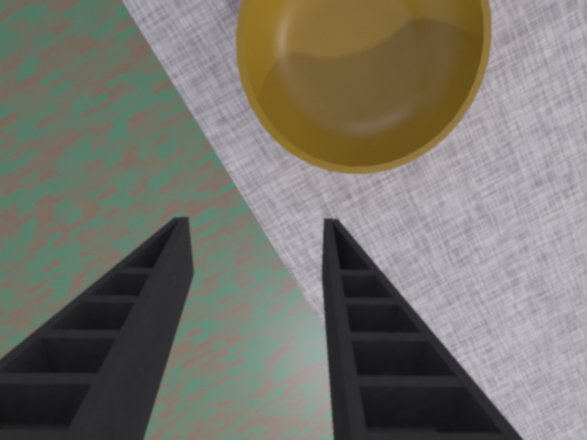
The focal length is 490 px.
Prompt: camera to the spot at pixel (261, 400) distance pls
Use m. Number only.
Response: 1.115

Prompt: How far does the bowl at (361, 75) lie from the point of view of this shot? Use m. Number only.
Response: 0.2

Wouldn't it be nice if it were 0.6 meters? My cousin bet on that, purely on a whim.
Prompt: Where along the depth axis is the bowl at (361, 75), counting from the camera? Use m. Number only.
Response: 0.2

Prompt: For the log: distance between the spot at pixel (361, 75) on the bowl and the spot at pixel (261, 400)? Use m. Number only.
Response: 1.031

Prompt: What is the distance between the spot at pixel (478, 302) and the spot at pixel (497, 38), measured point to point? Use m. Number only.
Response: 0.124

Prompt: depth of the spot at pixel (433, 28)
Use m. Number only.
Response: 0.192

